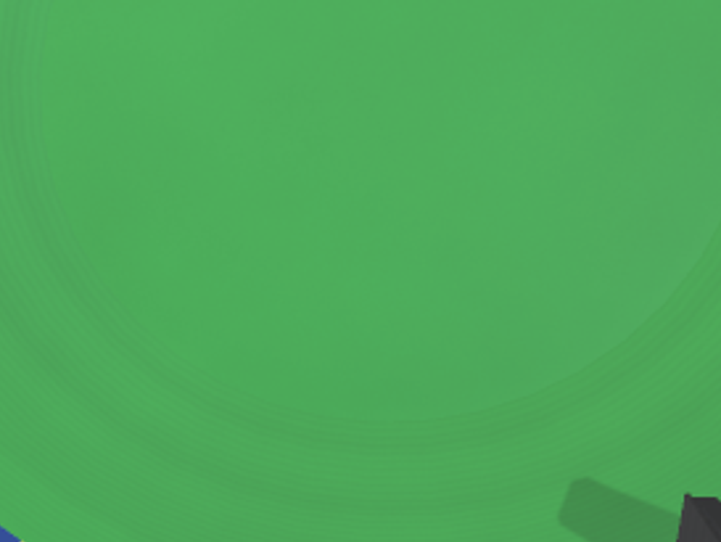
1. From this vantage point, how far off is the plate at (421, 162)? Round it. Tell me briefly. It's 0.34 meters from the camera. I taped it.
The camera is 0.34 meters from the plate at (421, 162).
